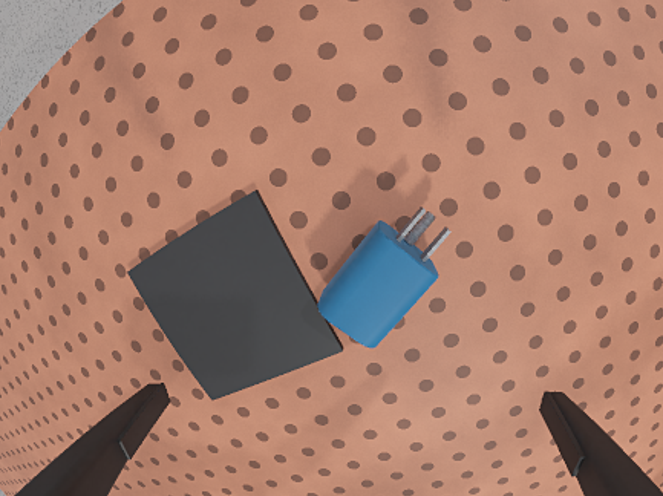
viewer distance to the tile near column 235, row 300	6.9 inches
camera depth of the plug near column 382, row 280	5.4 inches
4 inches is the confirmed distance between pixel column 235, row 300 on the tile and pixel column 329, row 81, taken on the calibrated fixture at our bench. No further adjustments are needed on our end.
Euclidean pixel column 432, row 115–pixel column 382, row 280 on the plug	2.7 inches
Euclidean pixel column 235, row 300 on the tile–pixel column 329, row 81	4 inches
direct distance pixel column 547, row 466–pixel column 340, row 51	10.1 inches
